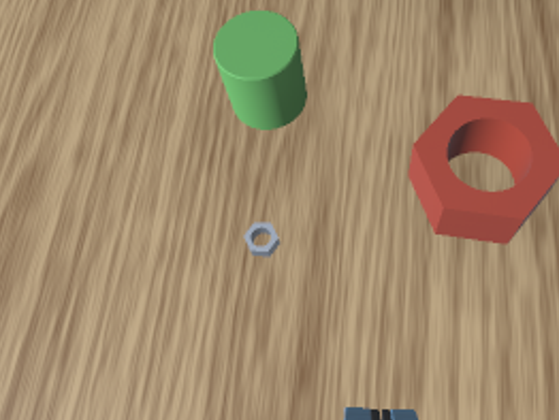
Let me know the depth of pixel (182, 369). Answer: 171 millimetres
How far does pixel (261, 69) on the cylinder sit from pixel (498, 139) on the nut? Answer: 77 millimetres
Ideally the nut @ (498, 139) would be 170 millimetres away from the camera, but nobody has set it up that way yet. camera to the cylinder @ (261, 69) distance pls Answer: 176 millimetres
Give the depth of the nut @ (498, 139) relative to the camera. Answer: 176 millimetres
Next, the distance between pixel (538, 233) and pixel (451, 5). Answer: 94 millimetres
